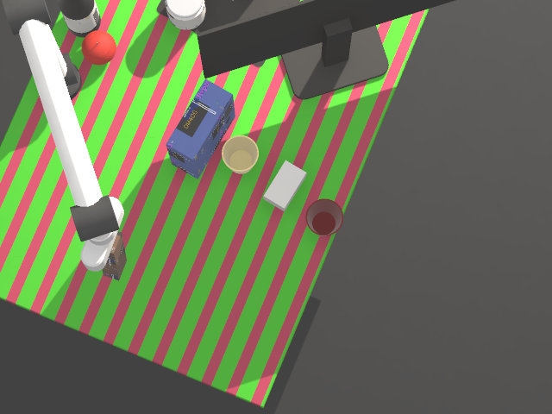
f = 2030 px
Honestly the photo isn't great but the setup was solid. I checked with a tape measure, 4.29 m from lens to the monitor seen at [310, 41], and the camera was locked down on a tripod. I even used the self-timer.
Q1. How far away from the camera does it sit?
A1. 4.29 m

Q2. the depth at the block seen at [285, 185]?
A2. 4.37 m

